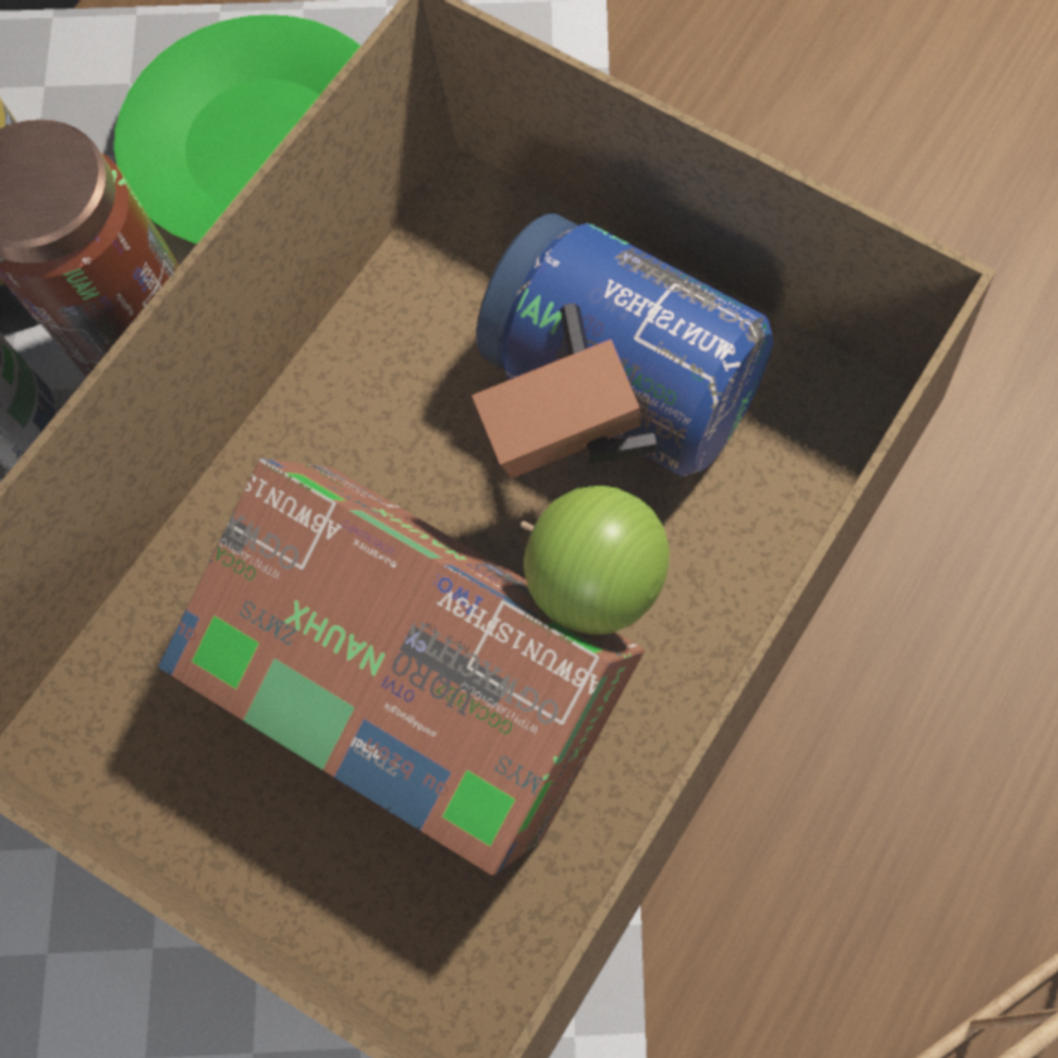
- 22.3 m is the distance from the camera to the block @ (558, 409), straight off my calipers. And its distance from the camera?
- It looks closer to 22.3 inches, so I'd double-check that 22.3 m.
